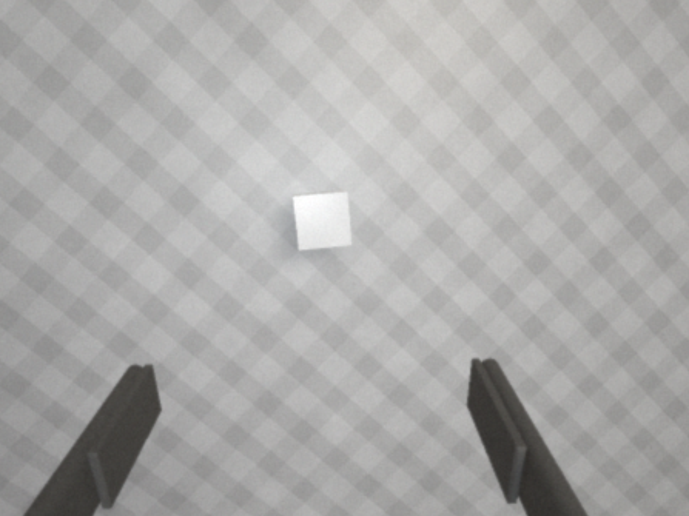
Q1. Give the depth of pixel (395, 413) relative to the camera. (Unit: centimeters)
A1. Estimated at 36.4 centimeters.

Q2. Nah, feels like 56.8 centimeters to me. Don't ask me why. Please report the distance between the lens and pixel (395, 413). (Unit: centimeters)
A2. Approximately 36.4 centimeters.

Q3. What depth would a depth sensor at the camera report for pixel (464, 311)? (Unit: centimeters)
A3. Looks like 35.4 centimeters.

